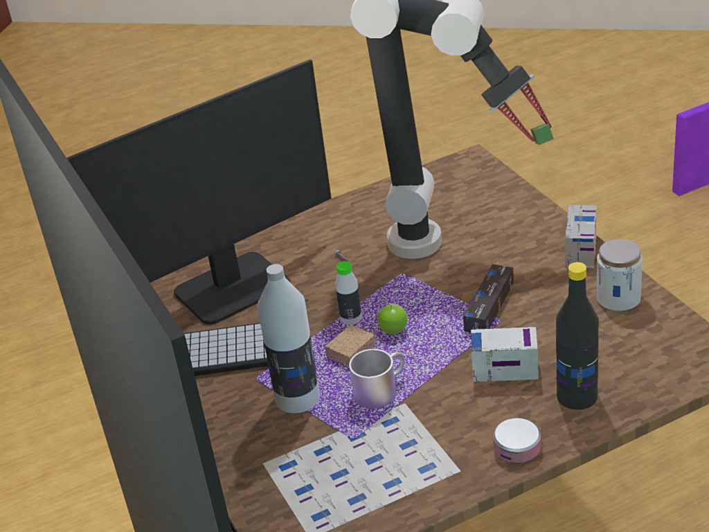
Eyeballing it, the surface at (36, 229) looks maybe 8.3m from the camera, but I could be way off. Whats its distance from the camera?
4.67m
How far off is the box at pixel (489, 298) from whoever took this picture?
2.51m
